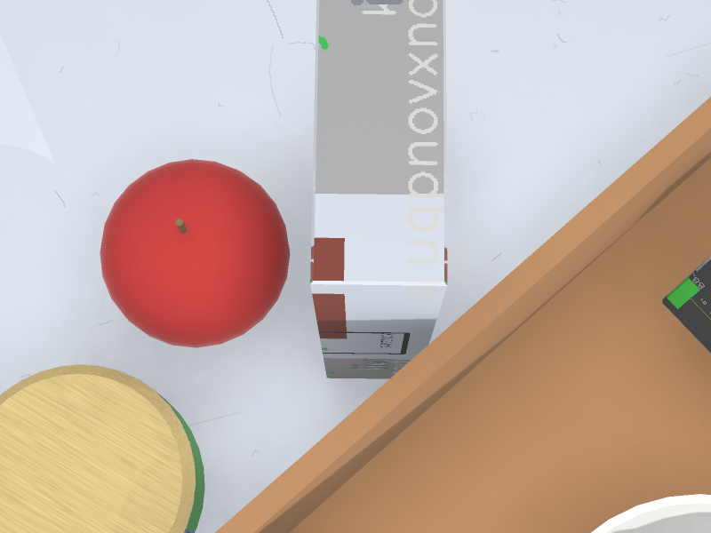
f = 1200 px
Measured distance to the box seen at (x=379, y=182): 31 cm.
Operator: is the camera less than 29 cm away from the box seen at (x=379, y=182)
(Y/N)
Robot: N.
